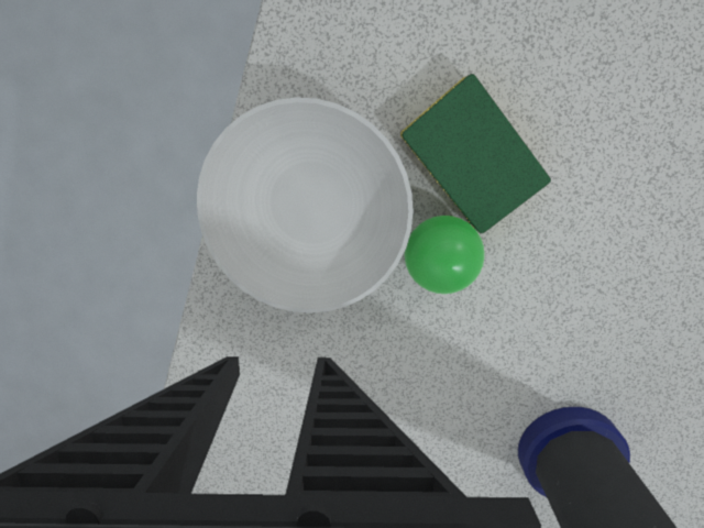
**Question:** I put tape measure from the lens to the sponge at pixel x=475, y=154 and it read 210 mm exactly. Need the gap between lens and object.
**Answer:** 210 mm.

